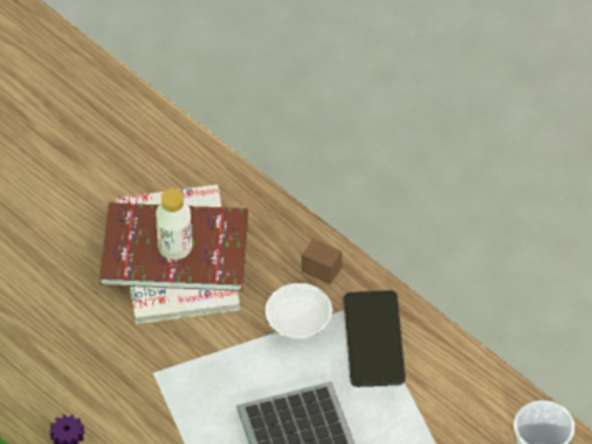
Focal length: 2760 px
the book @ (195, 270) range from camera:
3.7 metres.
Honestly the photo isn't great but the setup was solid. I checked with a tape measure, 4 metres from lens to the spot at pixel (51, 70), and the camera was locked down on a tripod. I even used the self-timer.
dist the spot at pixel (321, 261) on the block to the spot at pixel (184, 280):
0.19 metres.
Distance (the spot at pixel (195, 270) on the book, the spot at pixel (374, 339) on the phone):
0.26 metres.
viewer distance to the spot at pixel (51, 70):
4 metres.
